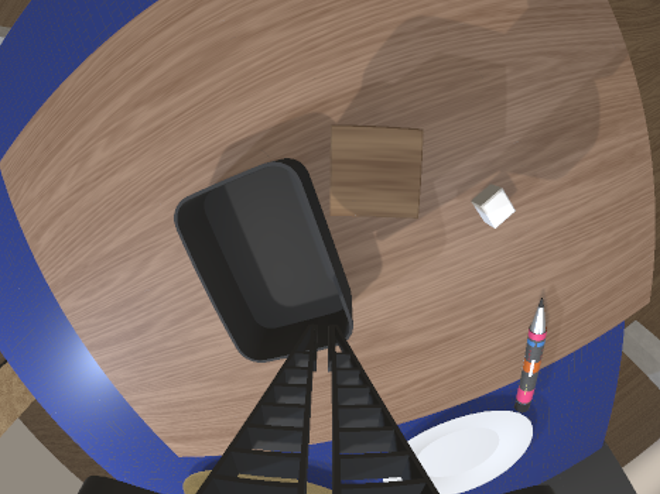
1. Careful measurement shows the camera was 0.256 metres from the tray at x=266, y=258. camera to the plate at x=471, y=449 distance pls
0.337 metres from the camera.
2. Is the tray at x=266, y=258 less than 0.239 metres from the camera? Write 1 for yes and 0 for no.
0
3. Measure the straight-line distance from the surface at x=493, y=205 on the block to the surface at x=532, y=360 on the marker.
0.18 metres
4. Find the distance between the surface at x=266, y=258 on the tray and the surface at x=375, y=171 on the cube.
0.122 metres
